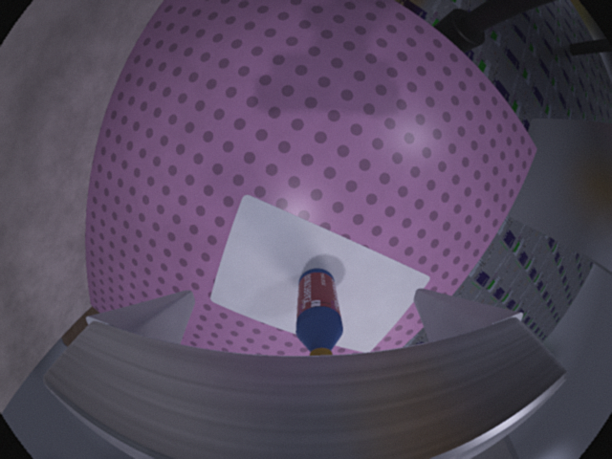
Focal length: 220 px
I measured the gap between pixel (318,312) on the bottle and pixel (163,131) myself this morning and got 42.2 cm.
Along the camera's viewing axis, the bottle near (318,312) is 30.5 cm out.
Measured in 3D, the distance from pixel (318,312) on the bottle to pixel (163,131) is 42.2 cm.
